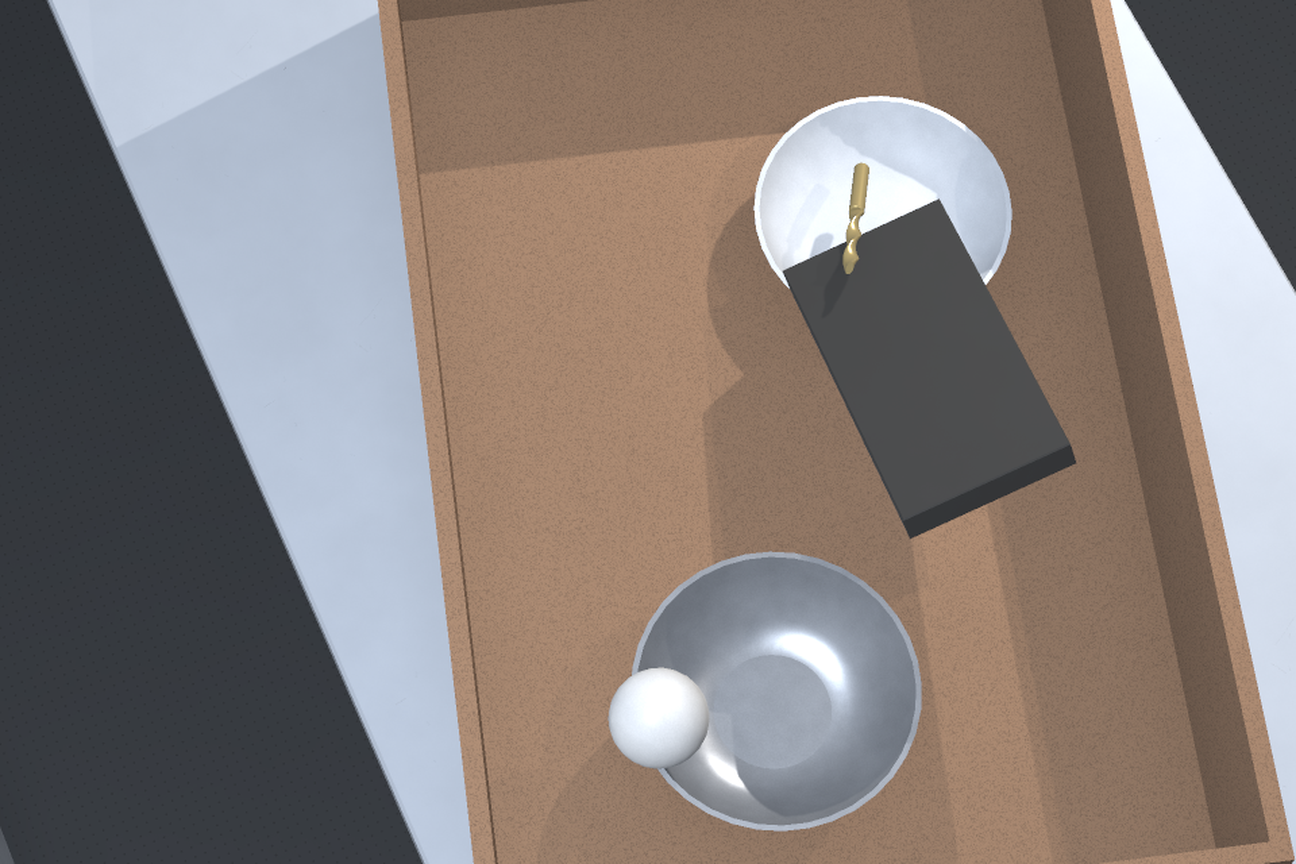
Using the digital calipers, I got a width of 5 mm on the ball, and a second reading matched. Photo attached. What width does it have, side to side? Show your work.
5 mm can't be right, so I'll go by the picture.
Depth ≈ 153.4 cm
Opposite edges: (609, 718), (708, 718)
Size in the image = 708 − 609 = 99 px
Focal length ≈ 3010 px
Actual size = depth × size in the image / focal length = 153.4 × 99 / 3010 = 5.0 cm
